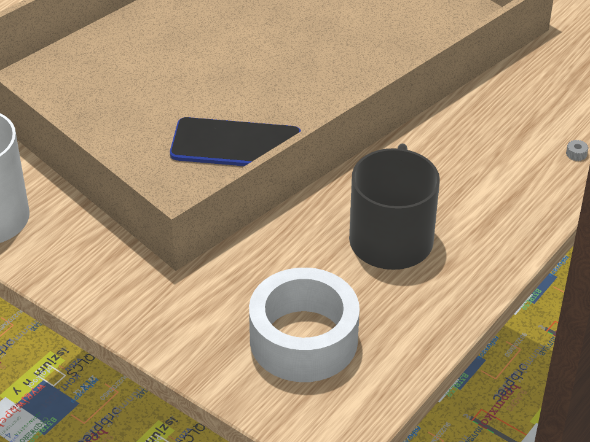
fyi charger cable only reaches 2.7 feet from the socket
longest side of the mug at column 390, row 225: 0.4 feet
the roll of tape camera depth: 4.5 feet
